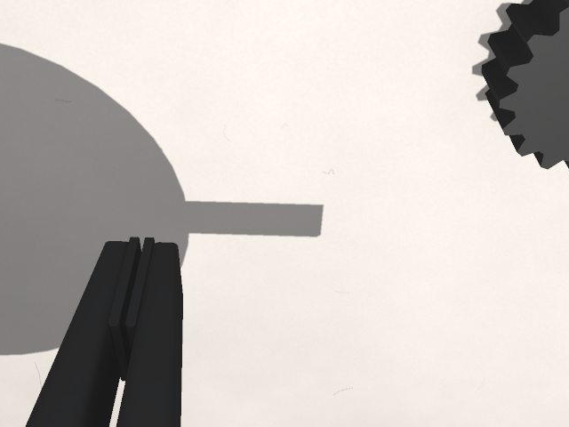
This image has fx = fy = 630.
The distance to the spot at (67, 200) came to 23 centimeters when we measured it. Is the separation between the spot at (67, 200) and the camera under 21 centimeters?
No.
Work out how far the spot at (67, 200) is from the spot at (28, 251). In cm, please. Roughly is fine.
3
